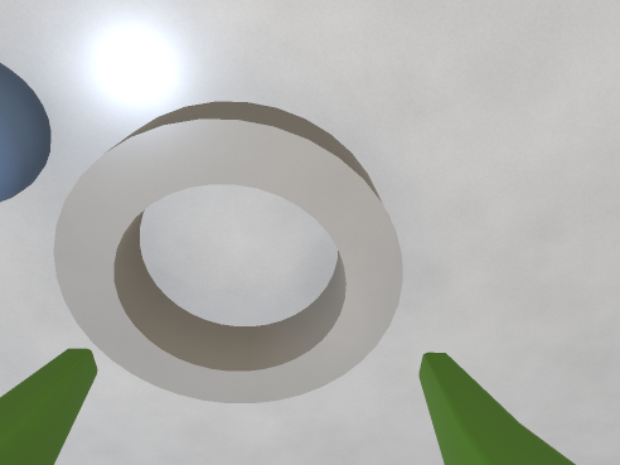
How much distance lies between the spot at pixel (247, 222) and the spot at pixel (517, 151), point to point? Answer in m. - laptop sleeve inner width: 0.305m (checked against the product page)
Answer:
0.096m.
